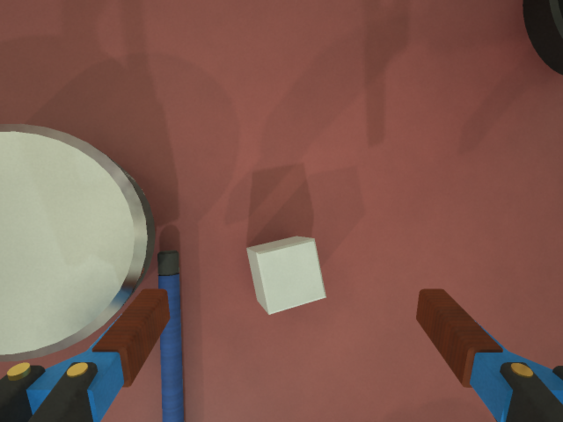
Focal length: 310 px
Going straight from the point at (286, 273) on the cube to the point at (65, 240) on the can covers 87 mm.
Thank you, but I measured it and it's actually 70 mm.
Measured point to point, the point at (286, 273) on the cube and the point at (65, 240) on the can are 70 mm apart.
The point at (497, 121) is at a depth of 174 mm.
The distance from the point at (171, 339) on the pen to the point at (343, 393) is 83 mm.
